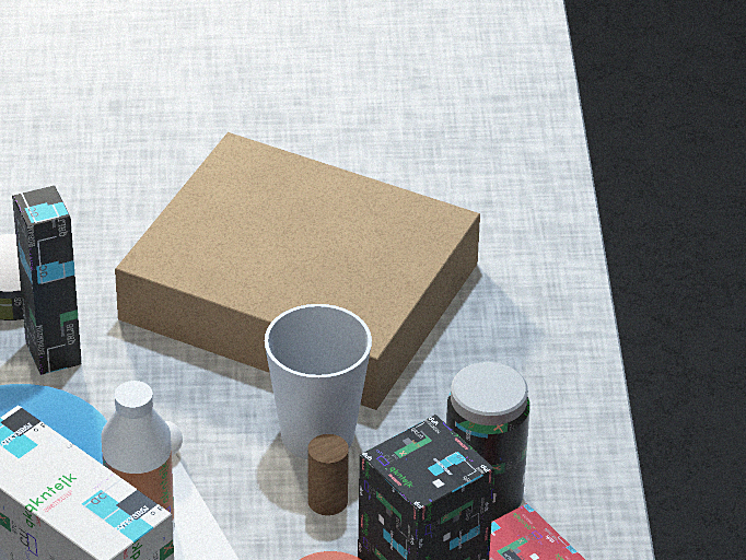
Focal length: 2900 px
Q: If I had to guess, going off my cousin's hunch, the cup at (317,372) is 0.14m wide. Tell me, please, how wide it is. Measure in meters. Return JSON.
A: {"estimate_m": 0.08}
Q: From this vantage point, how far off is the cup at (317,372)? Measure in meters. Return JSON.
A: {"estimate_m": 2.47}
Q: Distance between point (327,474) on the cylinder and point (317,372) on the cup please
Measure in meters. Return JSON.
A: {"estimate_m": 0.13}
